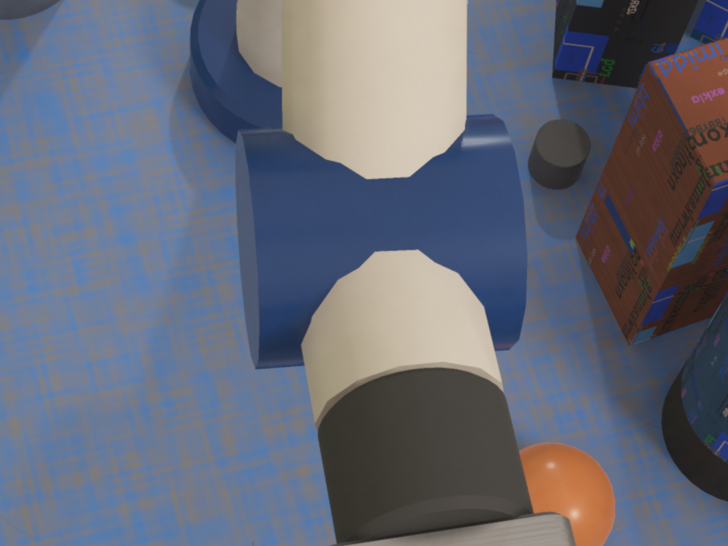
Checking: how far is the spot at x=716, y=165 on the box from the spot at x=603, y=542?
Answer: 17.9 centimetres
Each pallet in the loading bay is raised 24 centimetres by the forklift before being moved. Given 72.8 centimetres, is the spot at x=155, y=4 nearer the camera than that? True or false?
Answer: false
